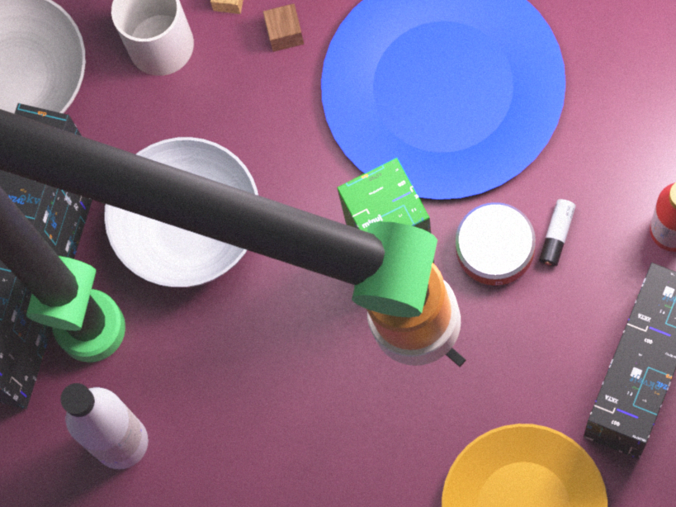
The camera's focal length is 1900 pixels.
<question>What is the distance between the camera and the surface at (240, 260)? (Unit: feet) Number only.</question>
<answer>6.8</answer>
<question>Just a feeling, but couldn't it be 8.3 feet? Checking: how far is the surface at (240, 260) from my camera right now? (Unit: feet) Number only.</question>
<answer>6.8</answer>
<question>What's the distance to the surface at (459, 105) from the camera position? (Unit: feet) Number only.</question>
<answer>6.9</answer>
